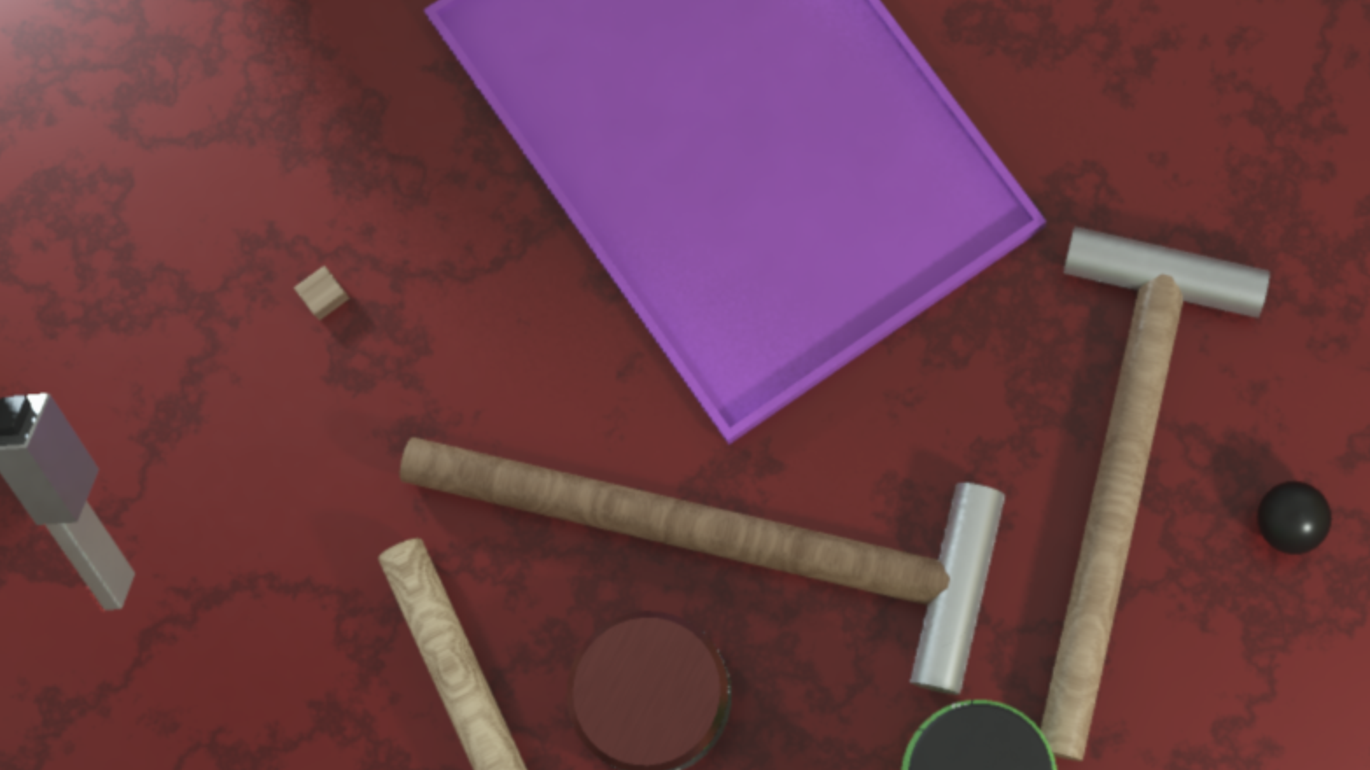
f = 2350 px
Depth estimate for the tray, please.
Around 1.33 m.
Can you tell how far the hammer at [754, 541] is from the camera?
Around 1.26 m.
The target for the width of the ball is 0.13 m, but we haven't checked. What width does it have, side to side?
Around 0.04 m.
